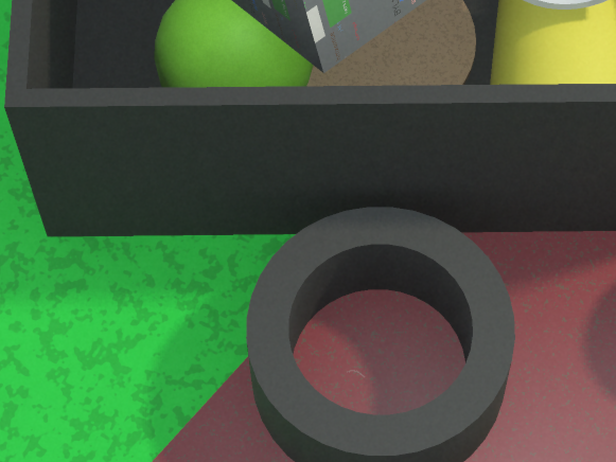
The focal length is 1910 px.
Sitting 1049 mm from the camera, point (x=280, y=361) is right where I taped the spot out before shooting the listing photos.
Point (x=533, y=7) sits 1109 mm from the camera.
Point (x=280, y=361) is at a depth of 1049 mm.
